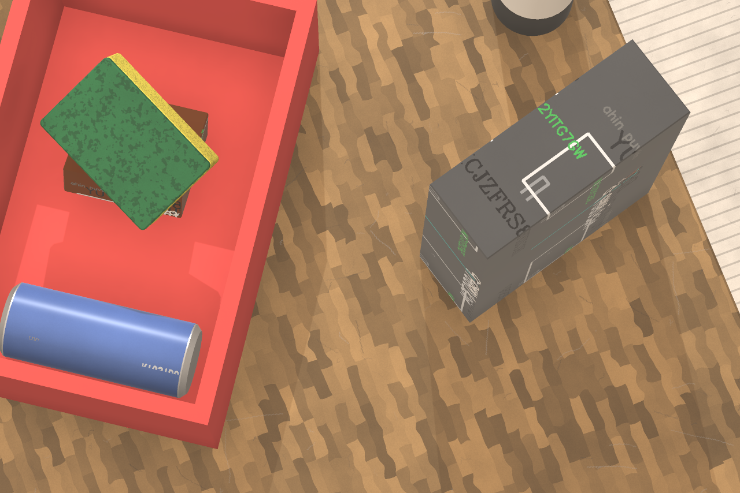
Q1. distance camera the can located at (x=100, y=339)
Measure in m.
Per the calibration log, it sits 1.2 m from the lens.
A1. 1.2 m

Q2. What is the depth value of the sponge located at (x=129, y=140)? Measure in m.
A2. 1.19 m

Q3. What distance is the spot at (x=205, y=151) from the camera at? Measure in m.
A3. 1.2 m

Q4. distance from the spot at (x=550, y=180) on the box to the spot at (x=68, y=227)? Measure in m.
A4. 0.29 m

